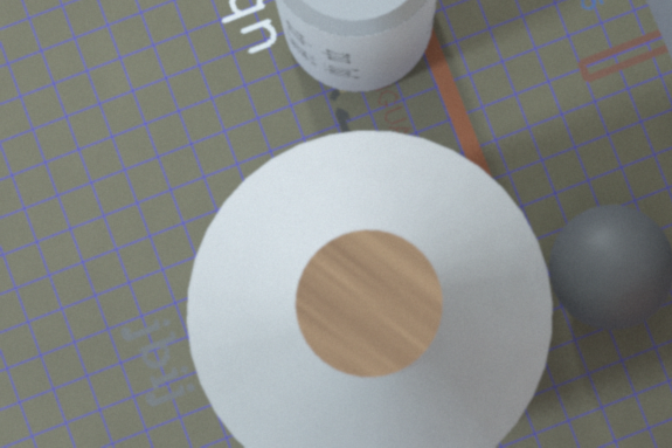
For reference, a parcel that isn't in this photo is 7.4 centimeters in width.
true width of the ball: 4.2 centimeters
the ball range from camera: 69 centimeters
